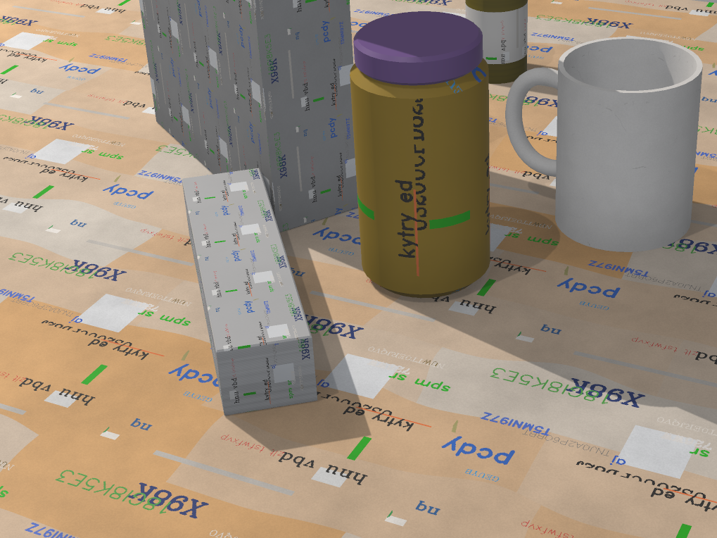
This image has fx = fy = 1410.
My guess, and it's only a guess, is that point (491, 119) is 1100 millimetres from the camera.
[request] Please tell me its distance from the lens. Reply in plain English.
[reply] Roughly 949 millimetres from the viewpoint.
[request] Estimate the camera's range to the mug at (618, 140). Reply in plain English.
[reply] Roughly 757 millimetres from the viewpoint.
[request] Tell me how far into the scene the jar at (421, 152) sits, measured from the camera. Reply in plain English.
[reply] Looks like 710 millimetres.
